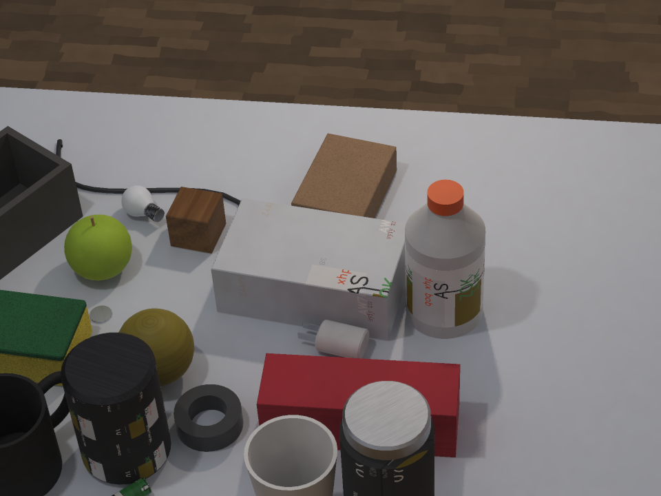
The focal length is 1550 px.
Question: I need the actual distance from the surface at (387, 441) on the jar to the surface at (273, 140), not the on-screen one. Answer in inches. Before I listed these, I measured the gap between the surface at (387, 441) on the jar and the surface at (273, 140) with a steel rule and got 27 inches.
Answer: 27 inches

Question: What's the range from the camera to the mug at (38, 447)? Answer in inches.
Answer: 62.4 inches

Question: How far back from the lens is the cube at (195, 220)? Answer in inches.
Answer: 72.3 inches

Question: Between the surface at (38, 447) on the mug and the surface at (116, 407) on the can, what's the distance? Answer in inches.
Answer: 4.2 inches

